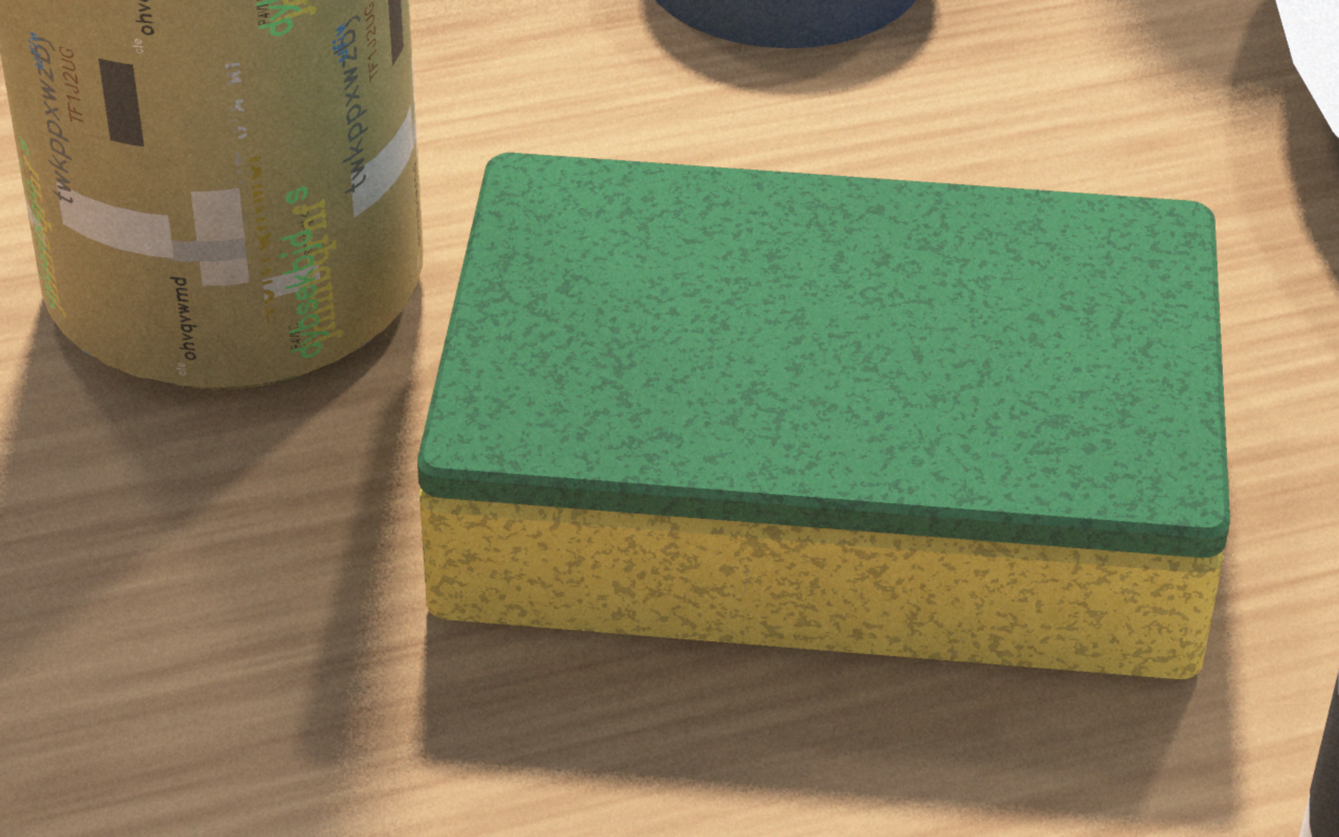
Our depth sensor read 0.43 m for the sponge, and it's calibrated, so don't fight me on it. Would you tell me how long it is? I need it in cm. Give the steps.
Depth = 43.0 cm, as given
Endpoints: (435, 379), (1227, 443)
Size in the image = sqrt((1227 - 435)^2 + (443 - 379)^2) = 795 px
Focal length ≈ 3020 px
Actual size = depth * size in the image / focal length = 43.0 * 795 / 3020 = 11.3 cm
